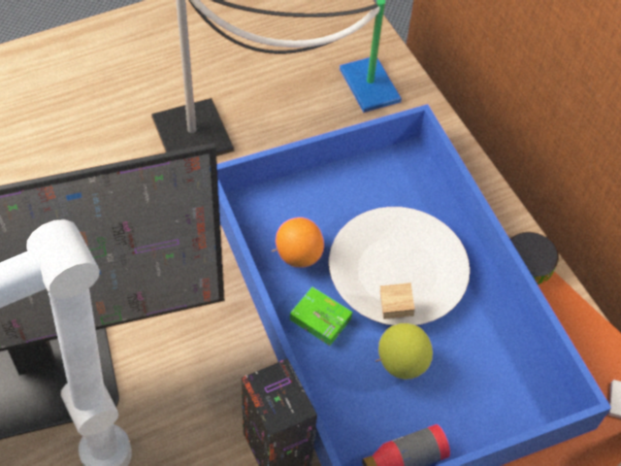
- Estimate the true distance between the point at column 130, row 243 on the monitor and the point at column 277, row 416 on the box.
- 28.9 cm
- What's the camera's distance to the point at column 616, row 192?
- 185.7 cm
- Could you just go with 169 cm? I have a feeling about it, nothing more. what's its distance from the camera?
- 185.7 cm
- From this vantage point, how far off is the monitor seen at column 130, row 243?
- 126 cm
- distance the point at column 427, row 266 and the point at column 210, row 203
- 49.8 cm
